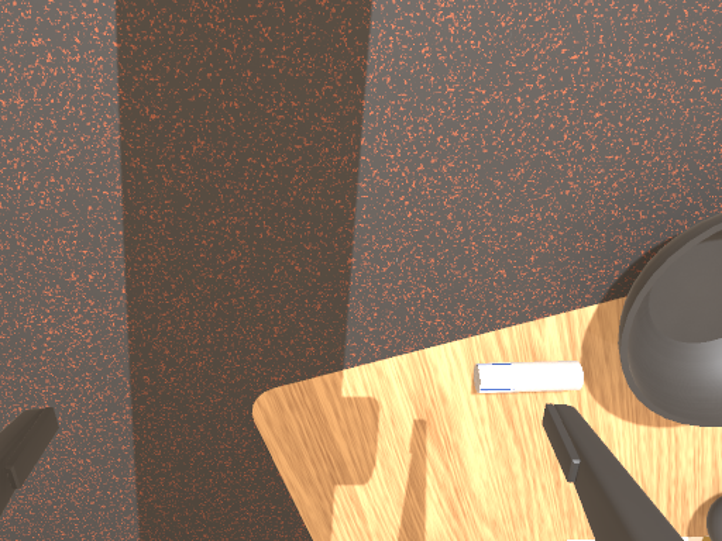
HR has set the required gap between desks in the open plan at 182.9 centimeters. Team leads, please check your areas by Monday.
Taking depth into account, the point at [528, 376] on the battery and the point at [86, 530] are 26 centimeters apart.
